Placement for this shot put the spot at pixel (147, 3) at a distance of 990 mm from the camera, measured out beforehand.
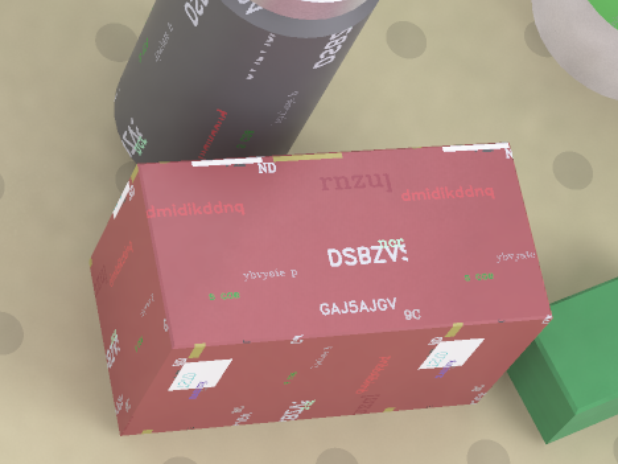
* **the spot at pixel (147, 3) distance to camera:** 990 mm
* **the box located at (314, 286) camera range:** 871 mm
